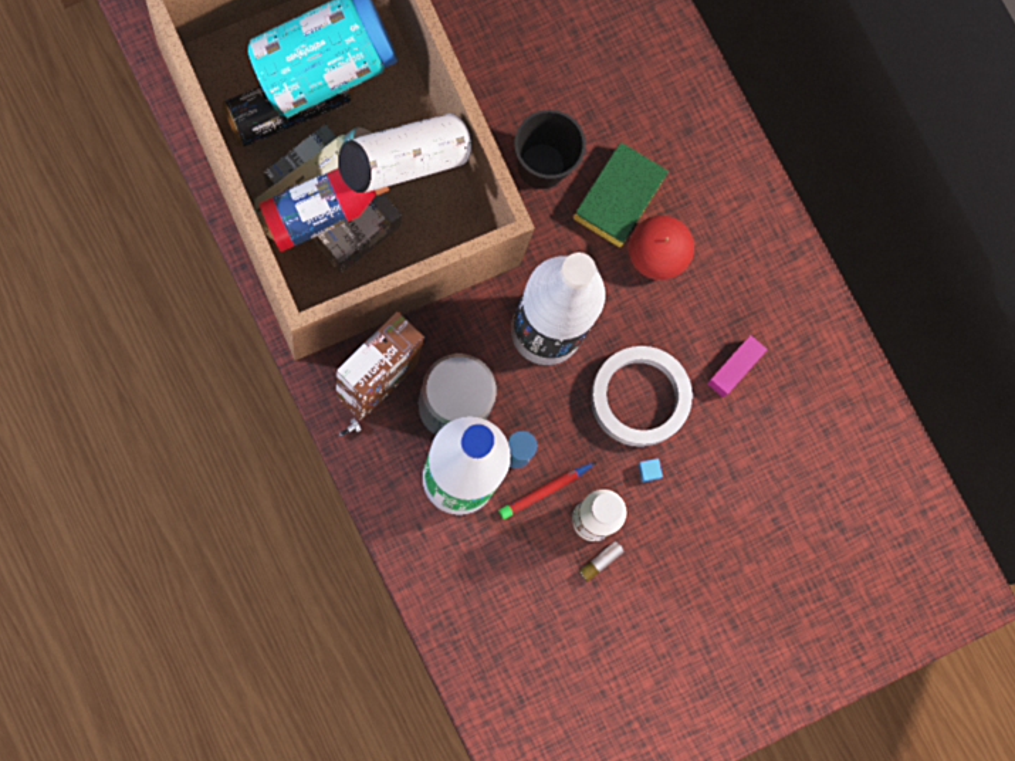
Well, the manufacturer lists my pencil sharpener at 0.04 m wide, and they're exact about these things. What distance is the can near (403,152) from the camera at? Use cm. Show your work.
True span ≈ 5.3 cm
Endpoints: (397, 126), (411, 178)
Span in pixels = sqrt((411 - 397)^2 + (178 - 126)^2) = 54 px
Focal length ≈ 2090 px
Distance from the camera = focal length * true span / span in pixels = 2090 * 5.3 / 54 = 205.1 cm
